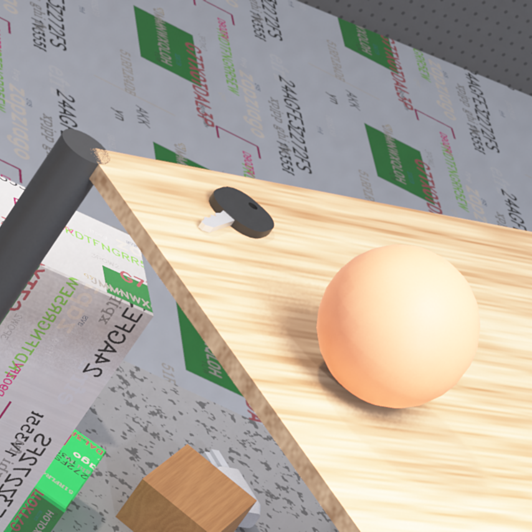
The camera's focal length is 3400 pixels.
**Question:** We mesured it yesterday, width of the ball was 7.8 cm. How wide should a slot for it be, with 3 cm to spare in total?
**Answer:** 10.8 cm

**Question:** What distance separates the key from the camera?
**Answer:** 173.8 cm

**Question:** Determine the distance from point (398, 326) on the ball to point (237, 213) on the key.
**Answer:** 15.8 cm

